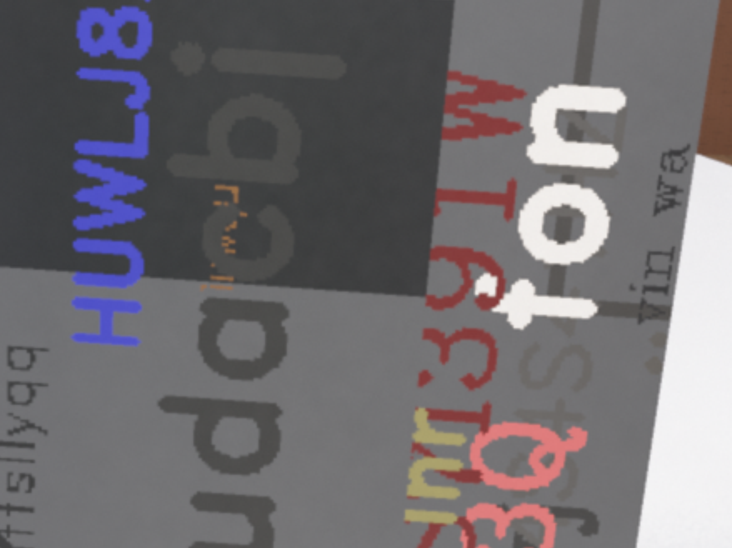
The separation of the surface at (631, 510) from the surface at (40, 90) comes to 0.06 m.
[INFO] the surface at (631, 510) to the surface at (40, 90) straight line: 0.06 m.
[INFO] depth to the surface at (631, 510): 0.15 m.
